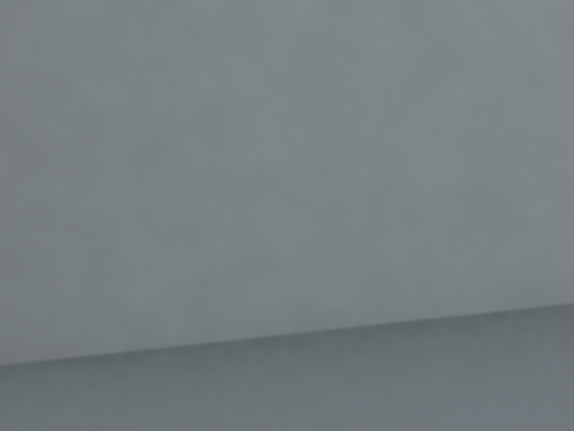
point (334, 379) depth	11.9 ft
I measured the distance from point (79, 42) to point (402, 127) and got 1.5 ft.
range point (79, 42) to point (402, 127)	1.5 ft
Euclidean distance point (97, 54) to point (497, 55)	1.8 ft
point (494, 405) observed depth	11.7 ft
